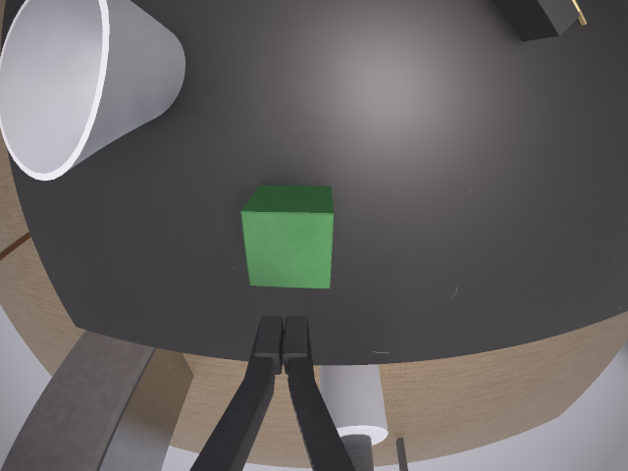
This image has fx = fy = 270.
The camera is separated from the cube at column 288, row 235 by 12.2cm.
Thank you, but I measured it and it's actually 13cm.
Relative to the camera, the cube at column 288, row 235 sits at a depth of 13cm.
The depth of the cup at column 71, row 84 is 9.8cm.
